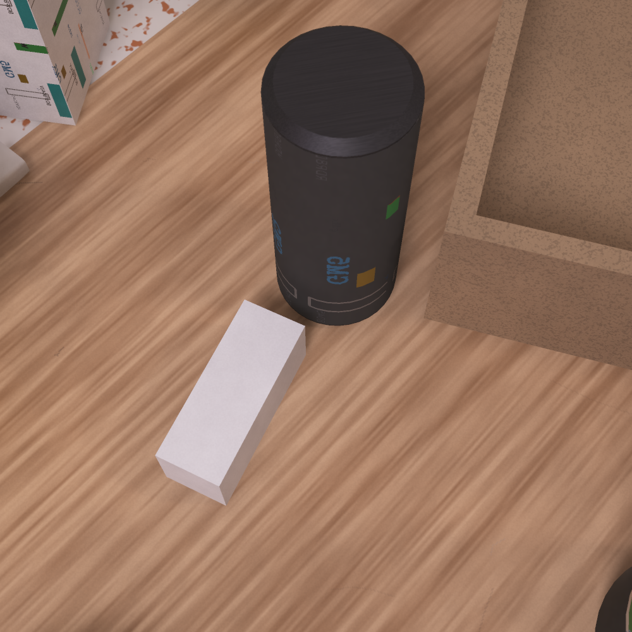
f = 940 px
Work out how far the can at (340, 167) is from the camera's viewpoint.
Estimated at 11.7 inches.
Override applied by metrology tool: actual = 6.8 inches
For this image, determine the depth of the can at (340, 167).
6.8 inches, going by the figure you gave.
